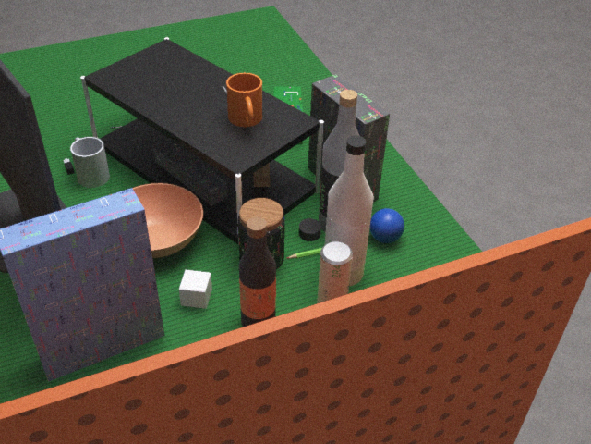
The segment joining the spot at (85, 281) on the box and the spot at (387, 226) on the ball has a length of 57.1 centimeters.
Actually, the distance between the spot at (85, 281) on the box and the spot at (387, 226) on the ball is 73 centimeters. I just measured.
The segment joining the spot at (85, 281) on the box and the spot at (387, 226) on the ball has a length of 73 centimeters.
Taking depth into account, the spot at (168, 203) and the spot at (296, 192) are 33.3 centimeters apart.
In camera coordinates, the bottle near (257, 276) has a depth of 145.2 centimeters.
